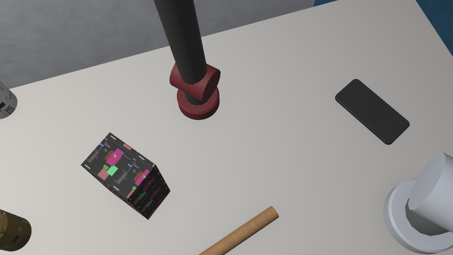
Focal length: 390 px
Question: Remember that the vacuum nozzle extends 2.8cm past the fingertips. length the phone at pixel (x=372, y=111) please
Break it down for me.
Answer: Distance ≈ 80.3 cm
Edges: (345, 87), (400, 135)
Size in the image = √((400 - 345)² + (135 - 87)²) = 73 px
True size = distance × size in the image / focal length = 80.3 × 73 / 390 = 15.0 cm
